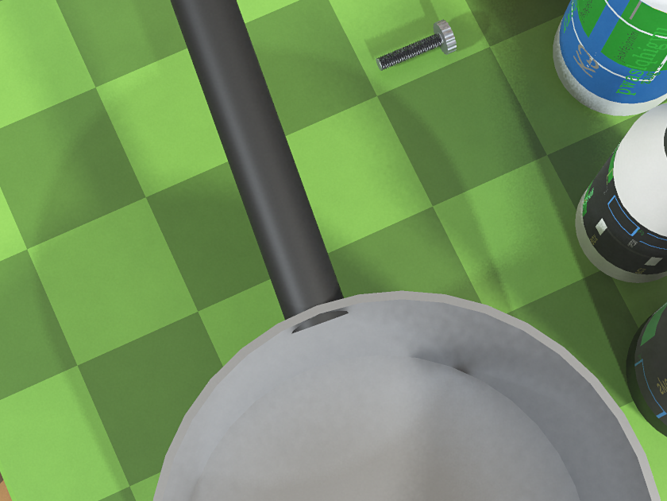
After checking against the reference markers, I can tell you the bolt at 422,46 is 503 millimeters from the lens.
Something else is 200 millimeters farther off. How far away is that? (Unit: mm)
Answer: 703 millimeters.
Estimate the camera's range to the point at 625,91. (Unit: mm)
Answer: 485 millimeters.
